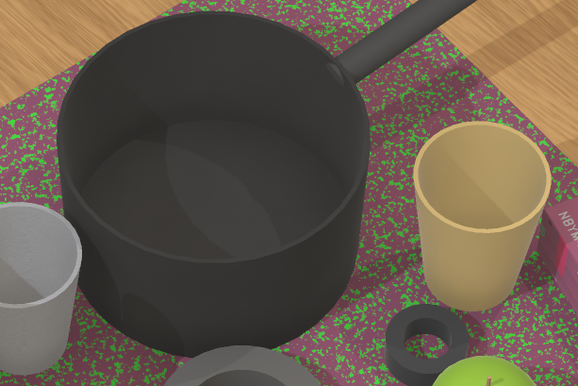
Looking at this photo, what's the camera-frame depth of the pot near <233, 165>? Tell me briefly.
Looks like 2.18 m.
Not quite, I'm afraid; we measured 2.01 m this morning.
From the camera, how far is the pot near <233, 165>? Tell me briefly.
2.01 m, going by the figure you gave.
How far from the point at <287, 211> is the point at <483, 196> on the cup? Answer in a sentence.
It comes to 0.12 m.
